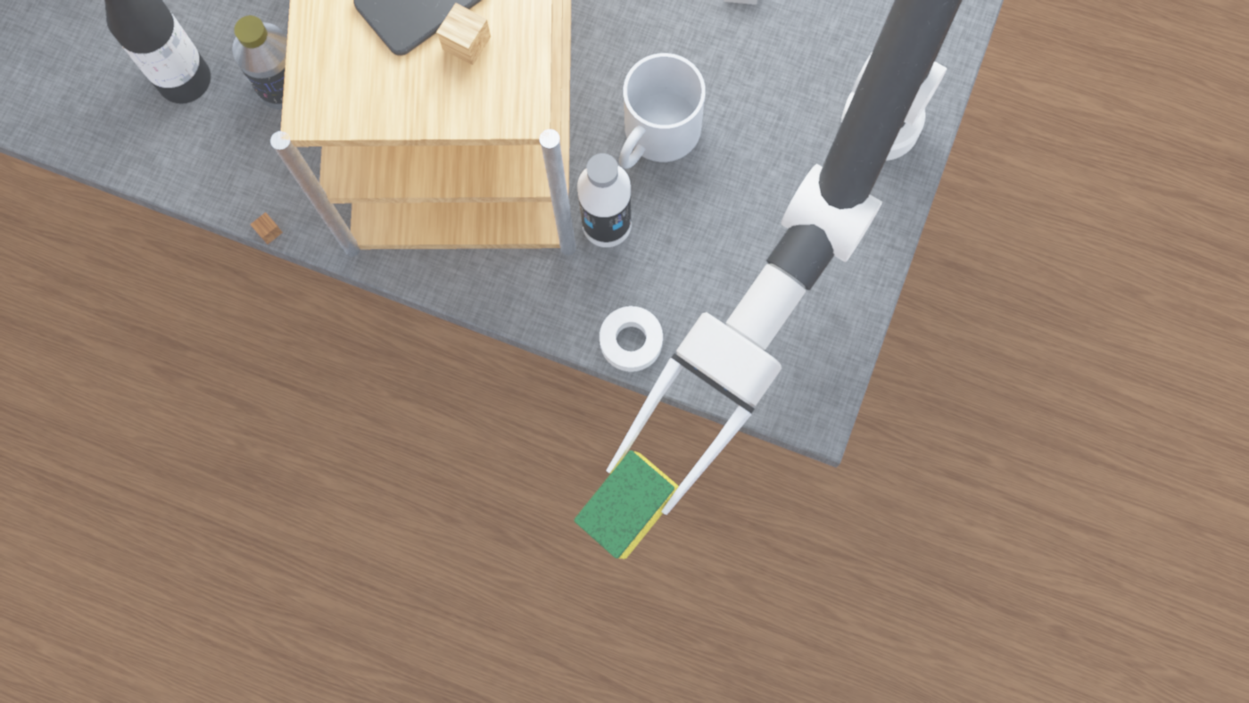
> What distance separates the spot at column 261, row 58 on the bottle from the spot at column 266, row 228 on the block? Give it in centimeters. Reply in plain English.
The distance from the spot at column 261, row 58 on the bottle to the spot at column 266, row 228 on the block is 17.4cm.
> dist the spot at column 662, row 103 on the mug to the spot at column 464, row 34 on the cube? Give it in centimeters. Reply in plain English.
As the crow flies, the spot at column 662, row 103 on the mug to the spot at column 464, row 34 on the cube is 36.3cm.
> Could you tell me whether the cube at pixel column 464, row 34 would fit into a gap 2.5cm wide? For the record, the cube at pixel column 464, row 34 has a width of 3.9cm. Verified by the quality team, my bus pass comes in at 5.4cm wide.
No.
